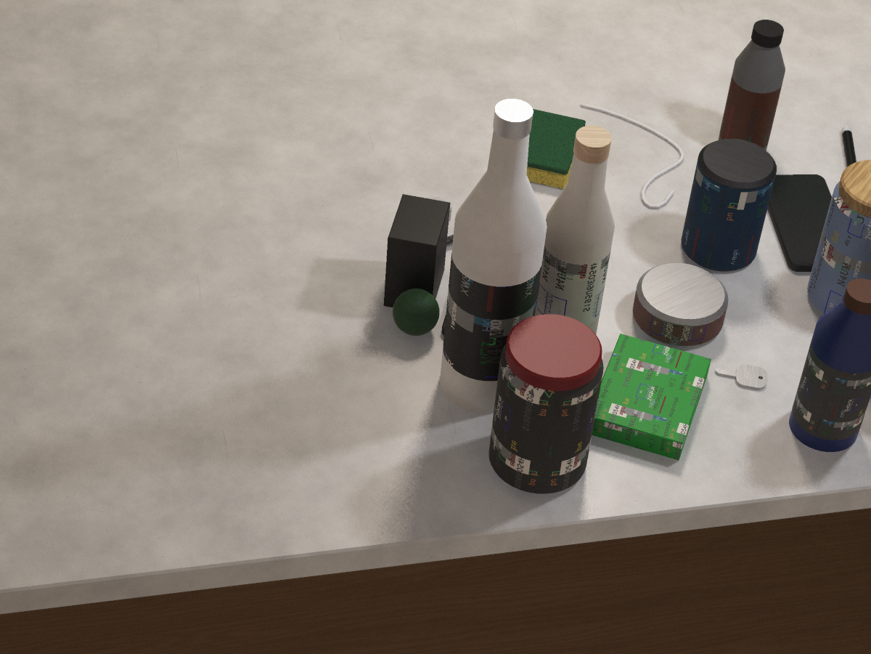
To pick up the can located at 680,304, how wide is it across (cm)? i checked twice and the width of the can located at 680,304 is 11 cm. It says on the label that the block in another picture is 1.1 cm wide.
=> 11 cm.
